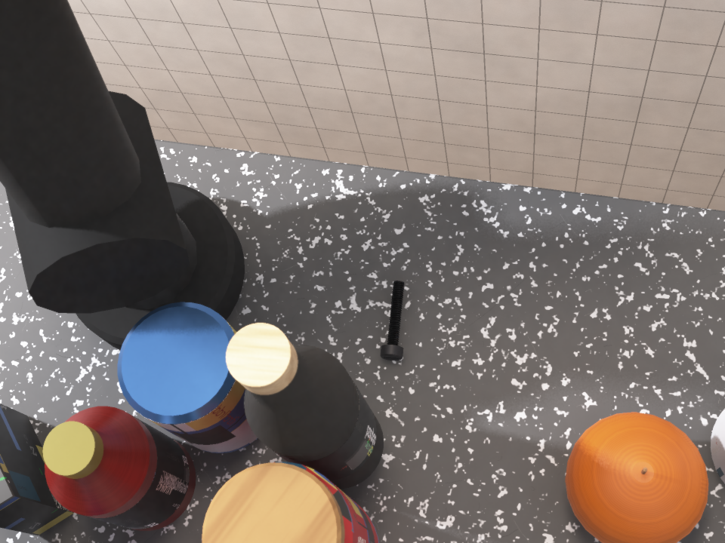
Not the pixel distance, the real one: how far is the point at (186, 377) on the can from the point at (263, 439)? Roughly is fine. The distance is about 8 centimetres.
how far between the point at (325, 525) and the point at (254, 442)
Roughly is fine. They're about 18 centimetres apart.
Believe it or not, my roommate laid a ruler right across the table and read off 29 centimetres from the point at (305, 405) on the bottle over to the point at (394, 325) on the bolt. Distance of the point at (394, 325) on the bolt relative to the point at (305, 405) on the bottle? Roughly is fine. From what you told me, 29 centimetres.
